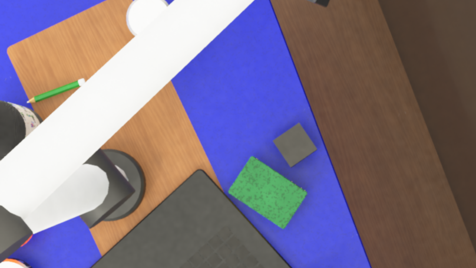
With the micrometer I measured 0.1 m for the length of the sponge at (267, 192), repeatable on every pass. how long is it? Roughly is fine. 0.1 m
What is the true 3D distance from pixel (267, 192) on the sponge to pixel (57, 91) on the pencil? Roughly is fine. 0.4 m
